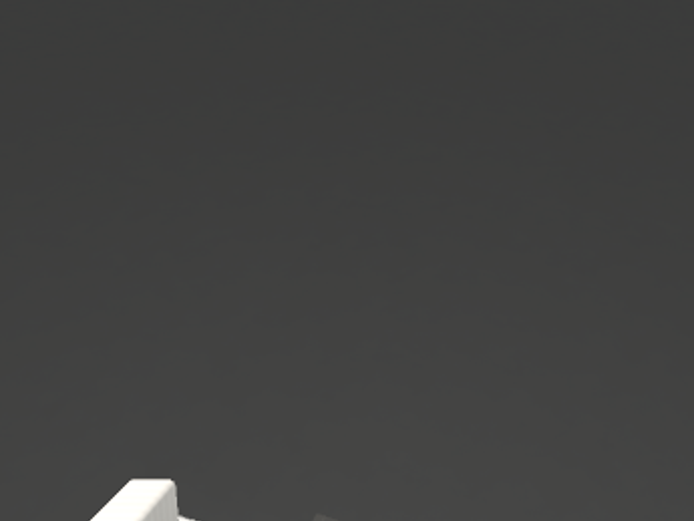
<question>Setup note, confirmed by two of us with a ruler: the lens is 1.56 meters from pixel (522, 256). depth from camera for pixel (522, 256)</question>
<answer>1.56 meters</answer>
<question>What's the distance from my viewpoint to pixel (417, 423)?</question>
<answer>~1.2 meters</answer>
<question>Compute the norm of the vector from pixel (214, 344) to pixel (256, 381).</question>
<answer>~0.14 meters</answer>
